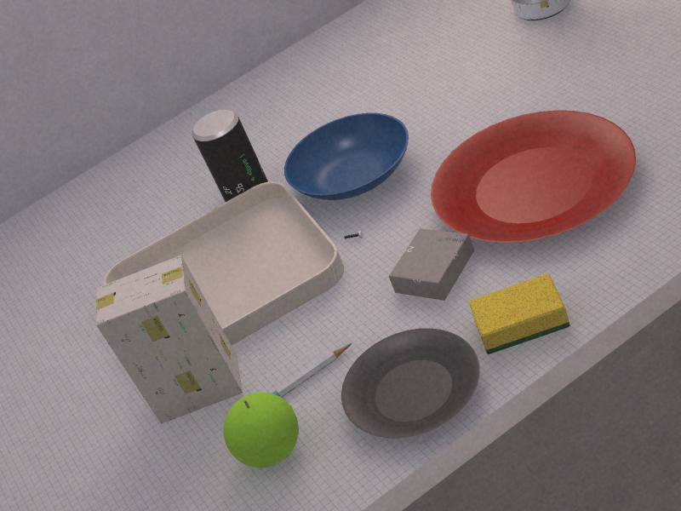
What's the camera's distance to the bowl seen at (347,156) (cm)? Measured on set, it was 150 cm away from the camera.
150 cm.

